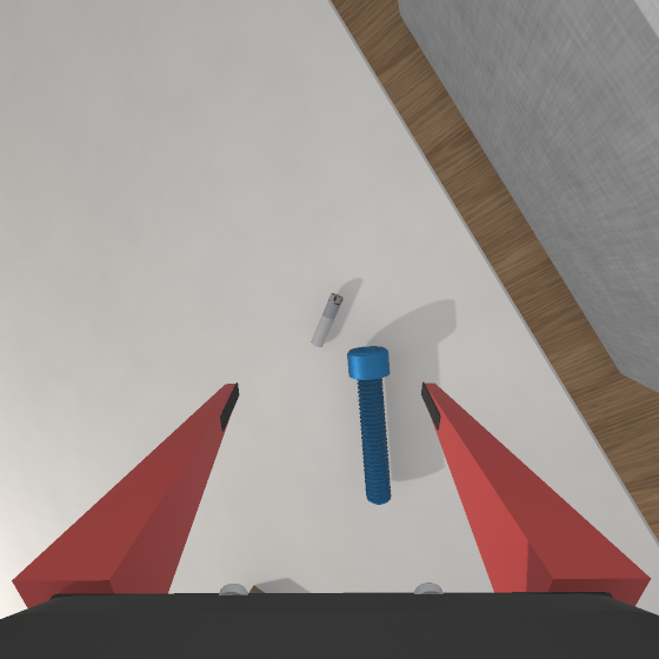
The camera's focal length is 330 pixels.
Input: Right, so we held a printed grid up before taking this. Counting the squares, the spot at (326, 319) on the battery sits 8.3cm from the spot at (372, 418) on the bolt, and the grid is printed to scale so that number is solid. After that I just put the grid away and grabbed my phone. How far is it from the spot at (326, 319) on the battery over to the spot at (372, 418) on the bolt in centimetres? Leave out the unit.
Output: 8.3
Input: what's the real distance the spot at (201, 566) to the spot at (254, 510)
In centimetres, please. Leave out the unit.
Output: 10.6
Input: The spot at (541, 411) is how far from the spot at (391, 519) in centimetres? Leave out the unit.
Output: 14.9
